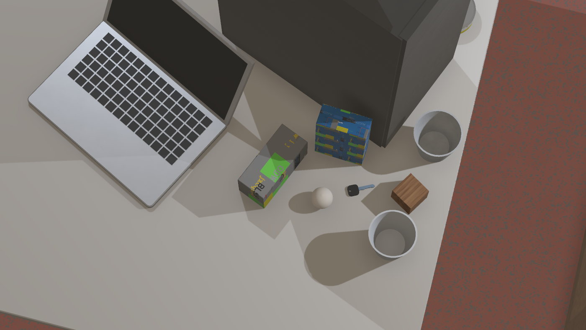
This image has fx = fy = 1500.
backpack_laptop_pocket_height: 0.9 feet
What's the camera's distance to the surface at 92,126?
9 feet
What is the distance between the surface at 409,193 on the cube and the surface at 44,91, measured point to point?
2.3 feet
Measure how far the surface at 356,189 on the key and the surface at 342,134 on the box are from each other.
0.6 feet
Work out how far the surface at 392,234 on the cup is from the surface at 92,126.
1.9 feet
